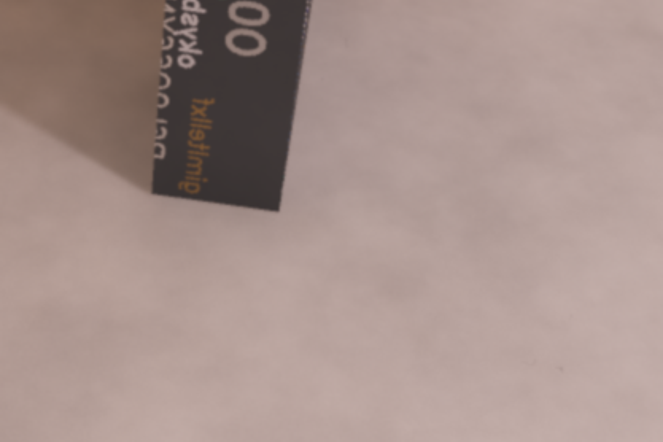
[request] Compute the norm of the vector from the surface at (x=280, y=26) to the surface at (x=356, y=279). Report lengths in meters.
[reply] About 0.11 metres
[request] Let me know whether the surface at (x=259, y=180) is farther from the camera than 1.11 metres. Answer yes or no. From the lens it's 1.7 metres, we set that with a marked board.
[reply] Yes
